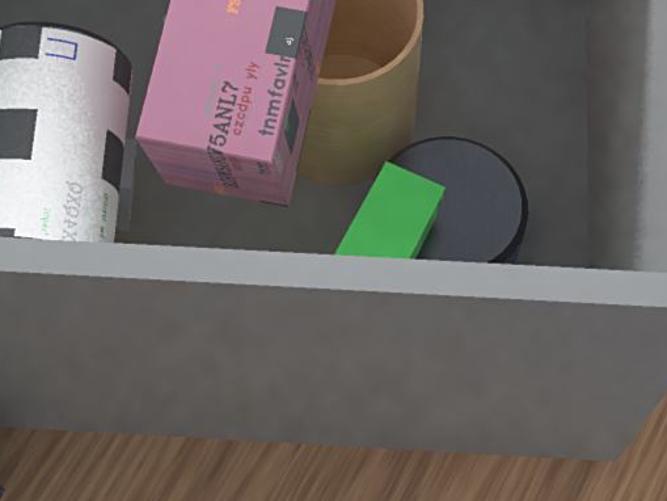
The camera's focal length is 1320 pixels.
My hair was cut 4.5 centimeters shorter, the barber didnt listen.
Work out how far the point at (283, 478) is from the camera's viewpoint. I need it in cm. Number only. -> 68.1
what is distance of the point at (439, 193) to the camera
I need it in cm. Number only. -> 67
